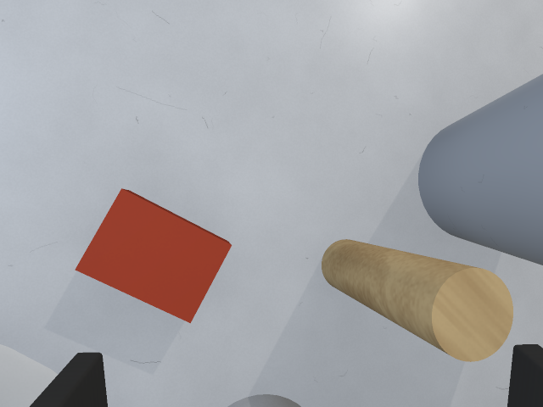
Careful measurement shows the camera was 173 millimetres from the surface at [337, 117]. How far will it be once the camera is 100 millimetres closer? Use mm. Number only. 73
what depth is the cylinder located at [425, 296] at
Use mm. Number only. 95
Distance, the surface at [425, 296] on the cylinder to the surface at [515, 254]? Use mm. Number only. 72
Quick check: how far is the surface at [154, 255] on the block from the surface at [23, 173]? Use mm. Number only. 63
